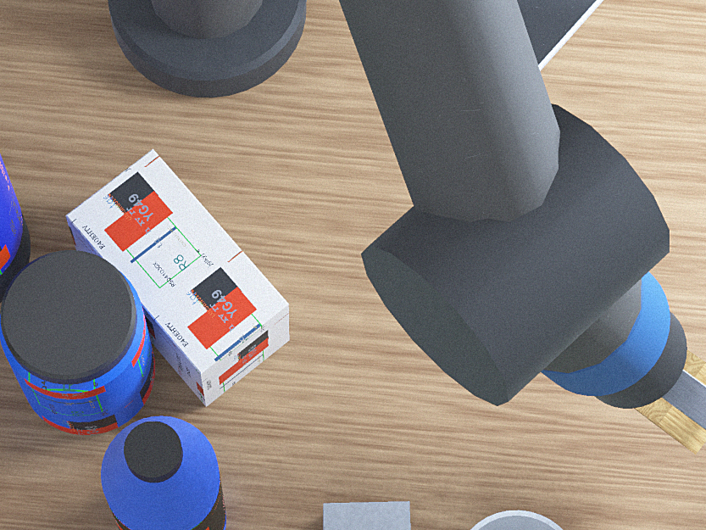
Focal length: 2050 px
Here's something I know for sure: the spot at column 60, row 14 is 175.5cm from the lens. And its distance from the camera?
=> 175.5cm
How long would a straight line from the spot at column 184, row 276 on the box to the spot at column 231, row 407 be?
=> 13.1cm
